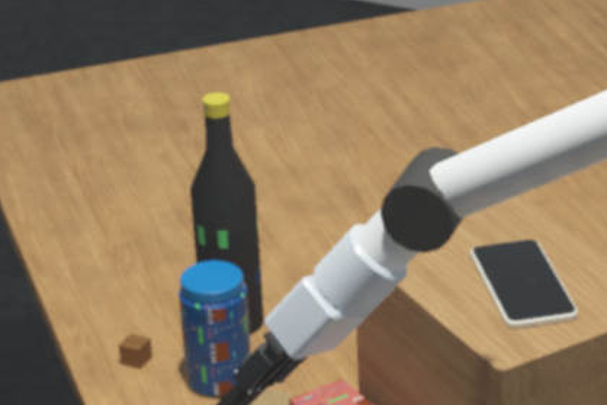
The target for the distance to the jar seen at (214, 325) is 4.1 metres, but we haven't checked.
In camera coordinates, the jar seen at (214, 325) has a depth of 2.27 metres.
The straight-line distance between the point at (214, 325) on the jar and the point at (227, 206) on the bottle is 0.15 metres.
